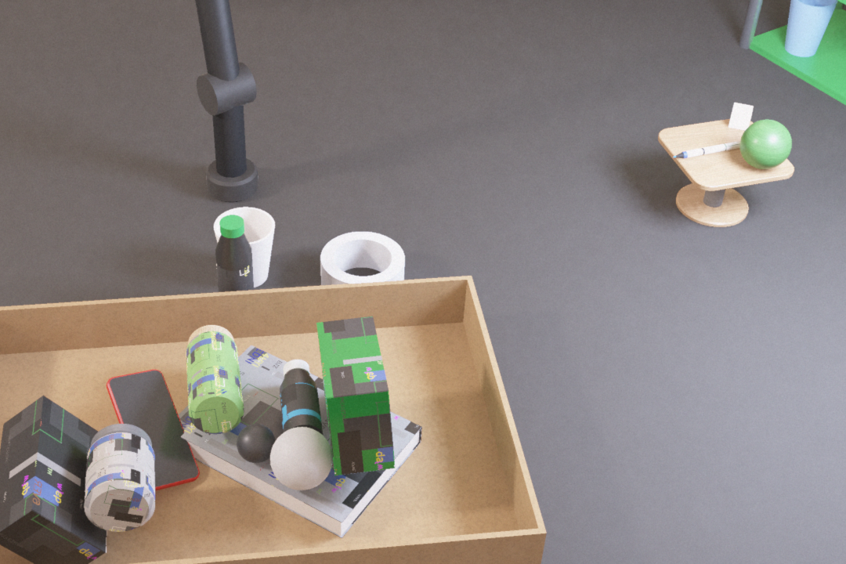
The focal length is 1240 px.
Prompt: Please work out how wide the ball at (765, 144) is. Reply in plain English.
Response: Measured across, the ball at (765, 144) comes to 0.07 meters.

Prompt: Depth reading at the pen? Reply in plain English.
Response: The distance between the lens and the pen is 1.7 meters.

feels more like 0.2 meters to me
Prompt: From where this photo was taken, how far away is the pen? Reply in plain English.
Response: The camera is separated from the pen by 1.7 meters.

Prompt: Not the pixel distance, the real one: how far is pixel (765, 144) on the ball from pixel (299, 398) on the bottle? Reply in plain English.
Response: From pixel (765, 144) on the ball to pixel (299, 398) on the bottle it is 0.73 meters.

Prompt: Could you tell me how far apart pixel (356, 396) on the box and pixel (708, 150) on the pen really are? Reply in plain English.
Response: The straight-line distance between pixel (356, 396) on the box and pixel (708, 150) on the pen is 0.72 meters.

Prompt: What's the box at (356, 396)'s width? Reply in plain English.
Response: The width across the box at (356, 396) works out to 0.06 meters.

